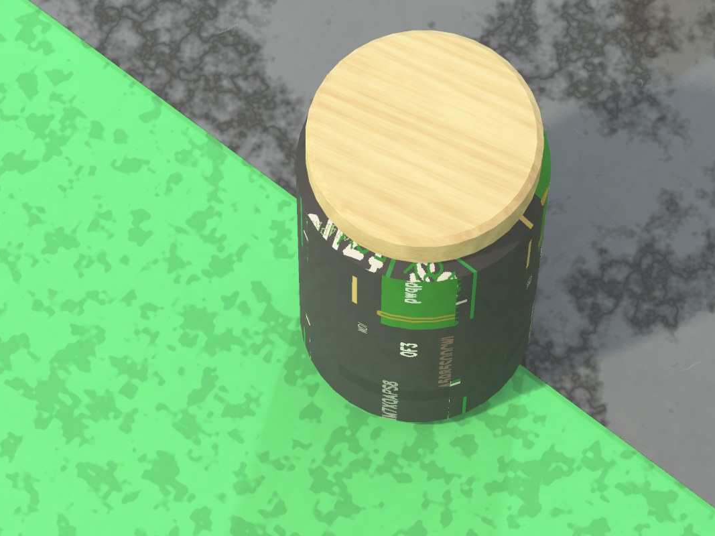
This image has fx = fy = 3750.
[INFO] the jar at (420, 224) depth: 103 cm
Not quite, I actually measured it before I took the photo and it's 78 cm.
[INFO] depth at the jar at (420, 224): 78 cm
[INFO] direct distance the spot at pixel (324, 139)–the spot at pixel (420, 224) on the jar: 2.8 cm
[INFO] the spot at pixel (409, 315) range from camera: 80.9 cm
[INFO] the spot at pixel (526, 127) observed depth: 78.9 cm
